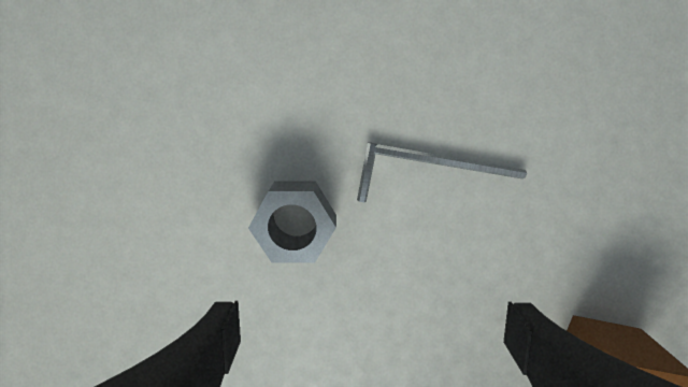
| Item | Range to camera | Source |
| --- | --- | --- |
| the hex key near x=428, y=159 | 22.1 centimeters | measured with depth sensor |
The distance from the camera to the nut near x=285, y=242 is 22.5 centimeters.
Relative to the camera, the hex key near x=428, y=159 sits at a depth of 22.1 centimeters.
